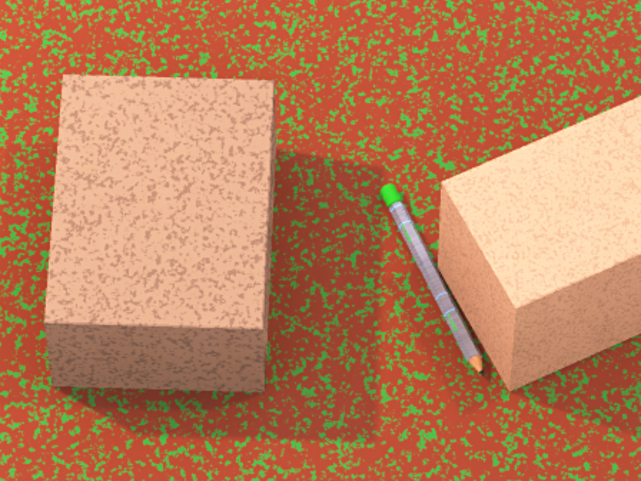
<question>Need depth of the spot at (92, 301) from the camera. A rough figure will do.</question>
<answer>2.3 m</answer>
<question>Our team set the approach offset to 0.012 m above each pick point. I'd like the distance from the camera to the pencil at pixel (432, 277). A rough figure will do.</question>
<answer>2.3 m</answer>
